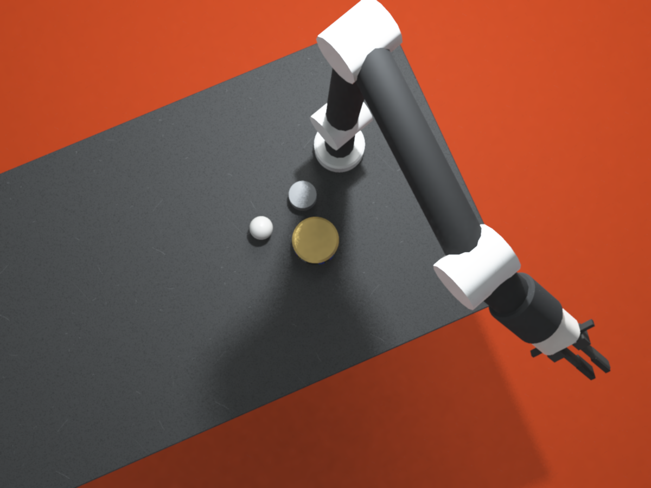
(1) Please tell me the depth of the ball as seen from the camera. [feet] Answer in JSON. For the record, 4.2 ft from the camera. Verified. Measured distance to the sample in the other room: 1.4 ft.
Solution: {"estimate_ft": 4.2}
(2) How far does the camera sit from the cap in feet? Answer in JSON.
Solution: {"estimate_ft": 4.3}
